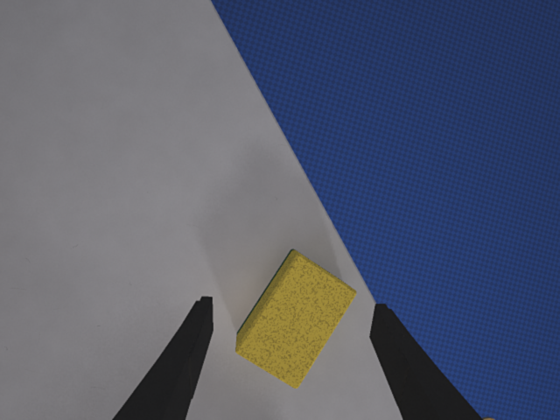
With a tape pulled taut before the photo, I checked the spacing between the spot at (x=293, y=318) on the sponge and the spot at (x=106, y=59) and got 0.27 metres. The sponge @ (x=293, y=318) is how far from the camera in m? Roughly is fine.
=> The camera is 0.23 metres from the sponge @ (x=293, y=318).
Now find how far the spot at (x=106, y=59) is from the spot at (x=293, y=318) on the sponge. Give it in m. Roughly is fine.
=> 0.27 metres, as you mentioned.
